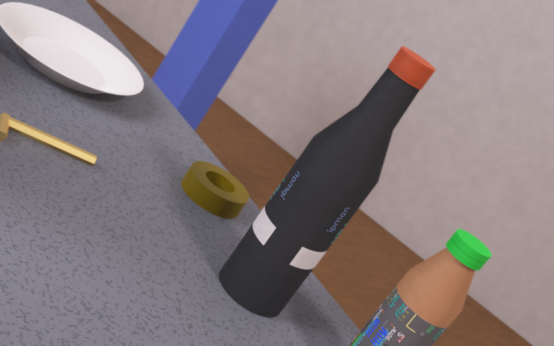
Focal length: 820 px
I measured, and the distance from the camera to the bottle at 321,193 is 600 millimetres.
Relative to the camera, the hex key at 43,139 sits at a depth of 666 millimetres.
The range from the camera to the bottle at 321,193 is 600 millimetres.
